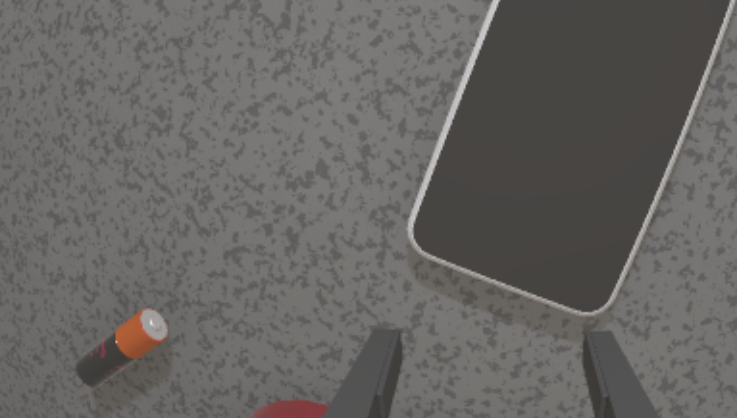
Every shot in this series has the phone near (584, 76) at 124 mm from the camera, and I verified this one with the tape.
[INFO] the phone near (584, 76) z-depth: 124 mm
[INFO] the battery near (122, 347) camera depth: 167 mm
